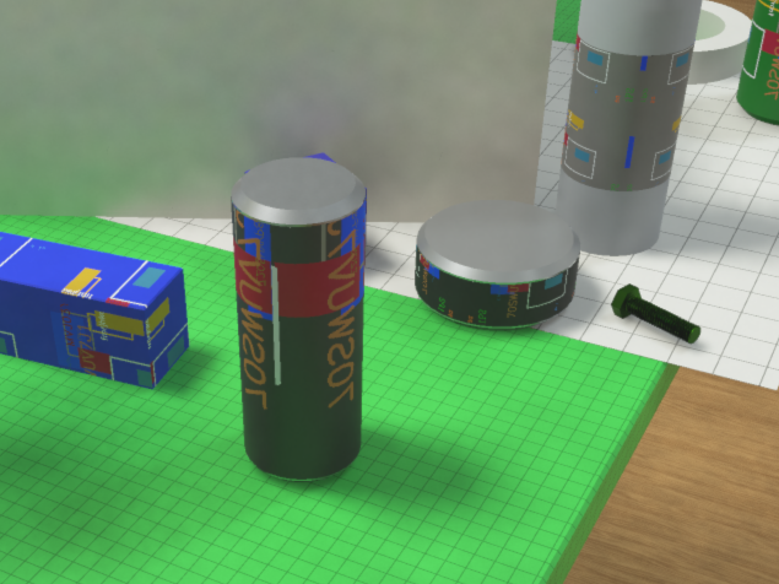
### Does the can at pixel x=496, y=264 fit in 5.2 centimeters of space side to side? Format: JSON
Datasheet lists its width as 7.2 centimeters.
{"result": false}

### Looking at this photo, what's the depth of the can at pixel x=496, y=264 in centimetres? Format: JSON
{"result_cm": 55.3}

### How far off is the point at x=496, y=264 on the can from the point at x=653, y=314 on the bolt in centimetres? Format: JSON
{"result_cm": 7.4}

